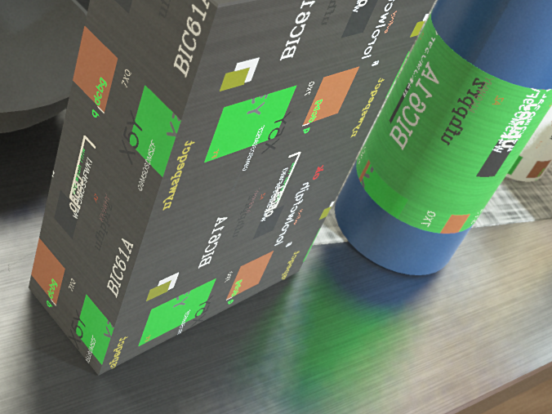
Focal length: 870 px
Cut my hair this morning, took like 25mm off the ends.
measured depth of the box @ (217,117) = 351mm.
